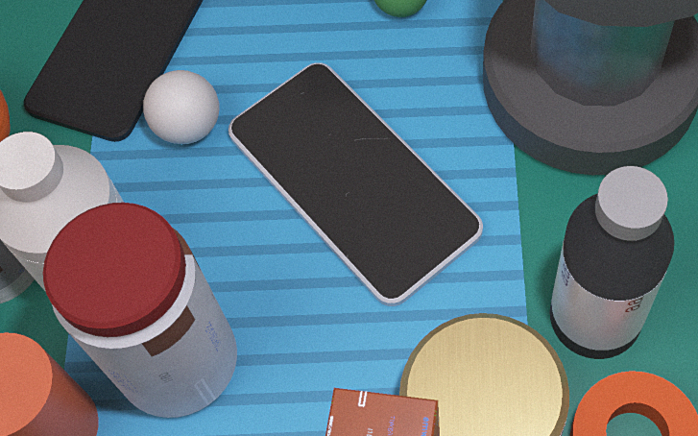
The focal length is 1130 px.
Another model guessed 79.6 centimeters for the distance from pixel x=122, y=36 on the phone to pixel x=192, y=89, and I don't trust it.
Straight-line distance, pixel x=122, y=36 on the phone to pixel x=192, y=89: 8.7 centimeters.
